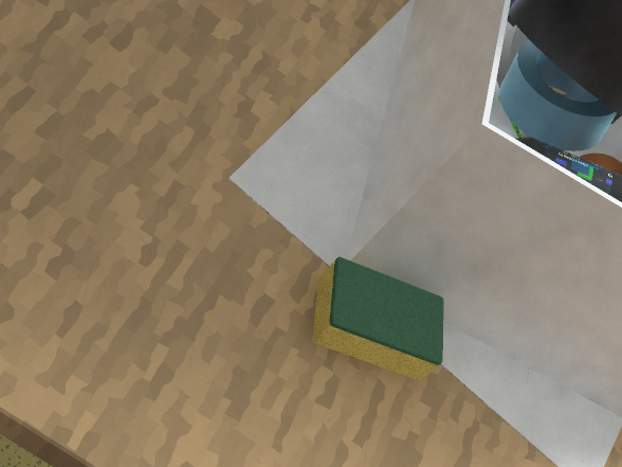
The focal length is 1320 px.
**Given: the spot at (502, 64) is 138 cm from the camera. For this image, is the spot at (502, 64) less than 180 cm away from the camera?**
Yes.

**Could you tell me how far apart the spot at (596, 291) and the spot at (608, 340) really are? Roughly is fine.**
7 cm.

